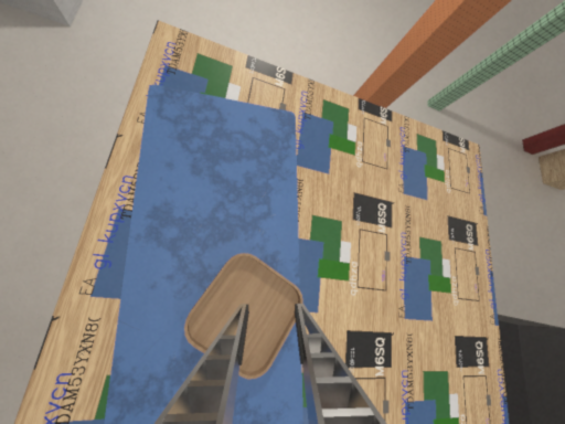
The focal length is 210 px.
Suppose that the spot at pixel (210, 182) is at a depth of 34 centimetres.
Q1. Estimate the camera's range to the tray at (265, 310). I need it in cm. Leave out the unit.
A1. 32

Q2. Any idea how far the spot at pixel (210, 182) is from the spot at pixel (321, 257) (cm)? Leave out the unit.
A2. 23

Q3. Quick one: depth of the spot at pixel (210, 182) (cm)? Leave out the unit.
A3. 34

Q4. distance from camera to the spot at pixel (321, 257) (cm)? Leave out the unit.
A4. 37

